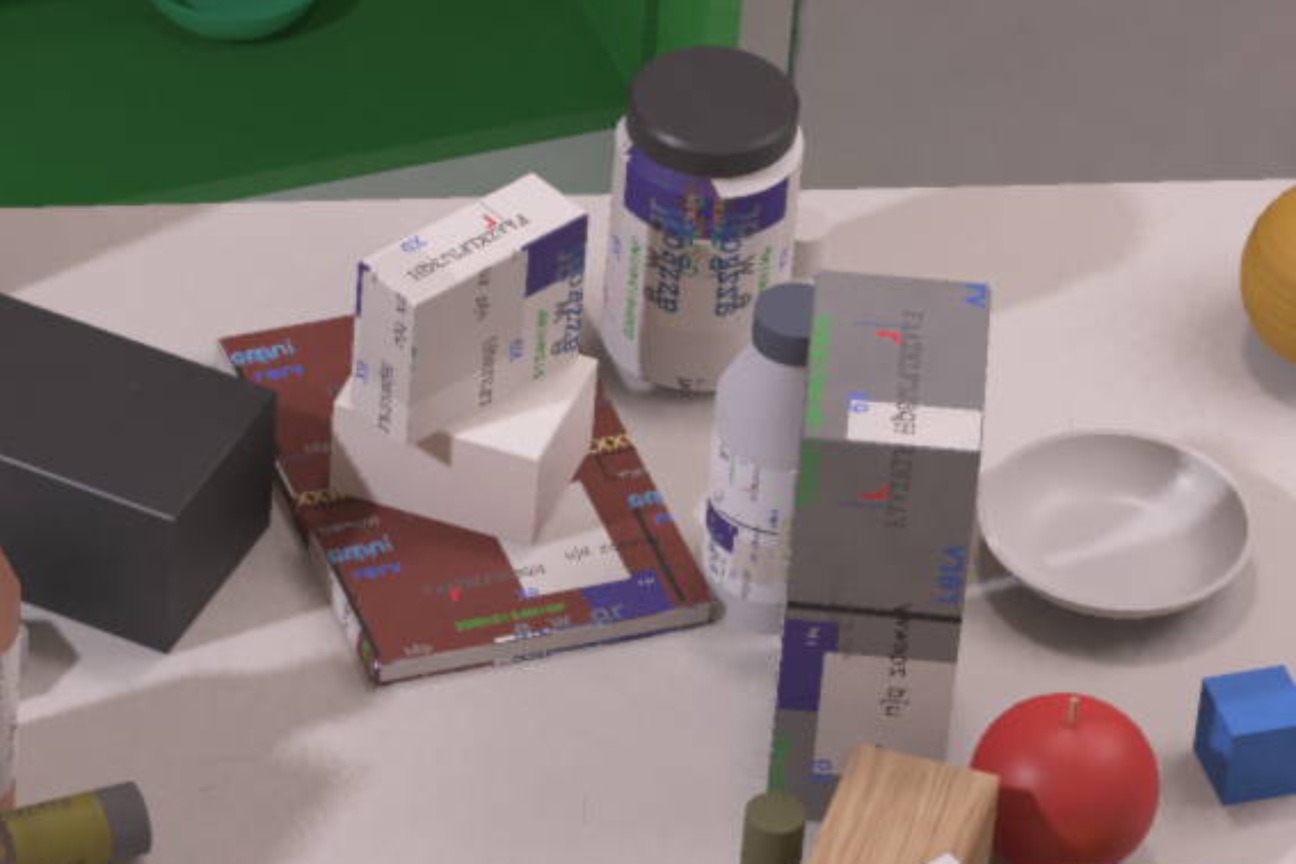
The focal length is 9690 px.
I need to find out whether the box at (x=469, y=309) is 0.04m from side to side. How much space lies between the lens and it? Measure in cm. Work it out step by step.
True span ≈ 9.3 cm
Edges: (353, 370), (586, 247)
Apparent span = √((586 - 353)² + (370 - 247)²) = 263 px
Distance from the camera = focal length · true span / apparent span = 9690 · 9.3 / 263 = 342.7 cm
